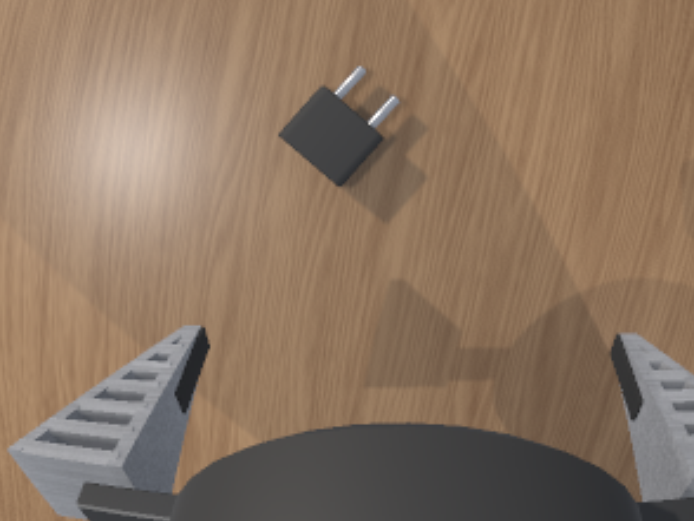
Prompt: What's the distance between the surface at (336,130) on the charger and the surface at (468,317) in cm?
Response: 10.5

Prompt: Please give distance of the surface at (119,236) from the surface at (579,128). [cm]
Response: 21.8

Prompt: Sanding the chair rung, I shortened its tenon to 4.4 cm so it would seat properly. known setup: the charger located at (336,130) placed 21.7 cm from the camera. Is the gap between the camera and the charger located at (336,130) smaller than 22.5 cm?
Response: Yes.

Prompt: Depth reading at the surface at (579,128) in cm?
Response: 23.1

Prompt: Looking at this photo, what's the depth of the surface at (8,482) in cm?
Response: 25.6

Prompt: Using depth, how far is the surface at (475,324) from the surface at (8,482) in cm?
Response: 25.8

